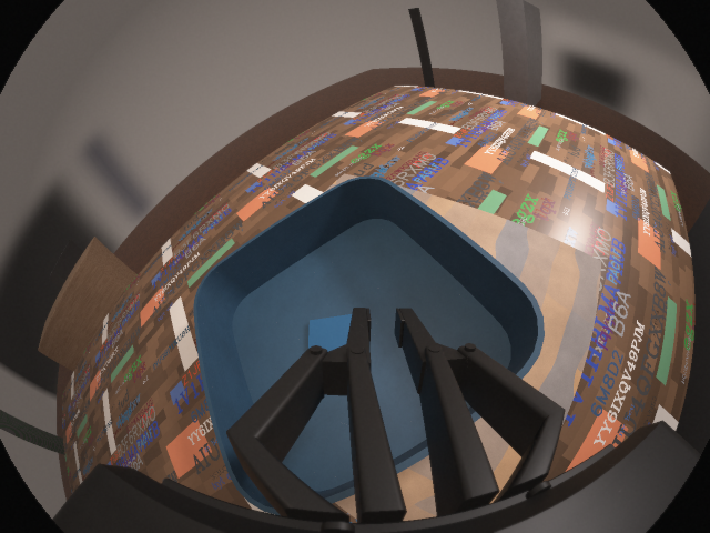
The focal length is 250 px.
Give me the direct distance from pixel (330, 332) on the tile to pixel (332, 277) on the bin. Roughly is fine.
About 0.07 m.

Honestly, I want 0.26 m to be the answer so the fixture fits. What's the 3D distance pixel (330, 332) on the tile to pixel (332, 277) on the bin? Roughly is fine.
About 0.07 m.

